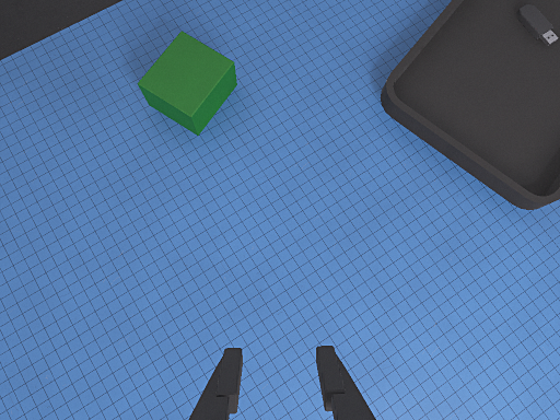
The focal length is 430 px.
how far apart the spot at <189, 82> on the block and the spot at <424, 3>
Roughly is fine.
The direct distance between the spot at <189, 82> on the block and the spot at <424, 3> works out to 26 centimeters.

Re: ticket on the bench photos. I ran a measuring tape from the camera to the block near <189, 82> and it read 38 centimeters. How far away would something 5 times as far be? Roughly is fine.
It works out to 190 centimeters.

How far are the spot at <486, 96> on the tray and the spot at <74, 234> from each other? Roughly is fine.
As the crow flies, the spot at <486, 96> on the tray to the spot at <74, 234> is 41 centimeters.

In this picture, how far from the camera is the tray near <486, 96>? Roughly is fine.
The camera sees the tray near <486, 96> at a depth of 43 centimeters.

